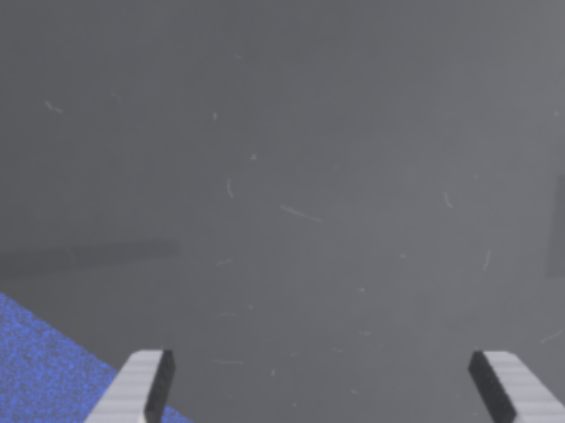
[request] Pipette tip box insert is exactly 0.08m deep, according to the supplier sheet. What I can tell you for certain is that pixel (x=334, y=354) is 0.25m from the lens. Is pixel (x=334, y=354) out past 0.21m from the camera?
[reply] Yes.
